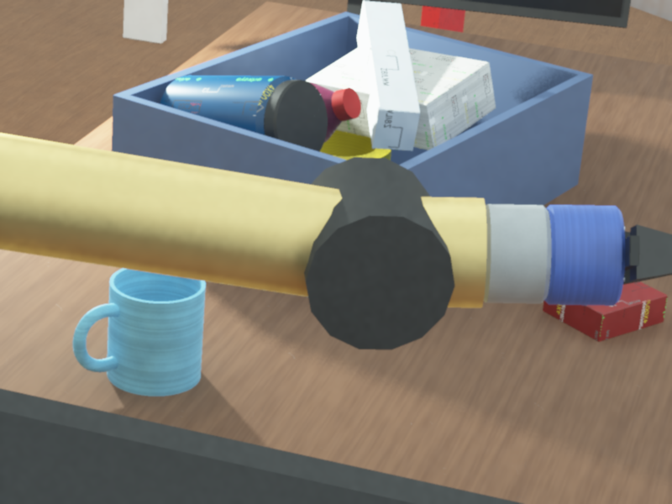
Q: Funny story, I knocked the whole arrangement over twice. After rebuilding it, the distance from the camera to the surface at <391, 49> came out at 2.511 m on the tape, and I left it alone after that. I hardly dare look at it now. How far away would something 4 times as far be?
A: 10.044 m
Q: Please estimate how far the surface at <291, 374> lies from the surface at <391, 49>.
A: approx. 0.647 m
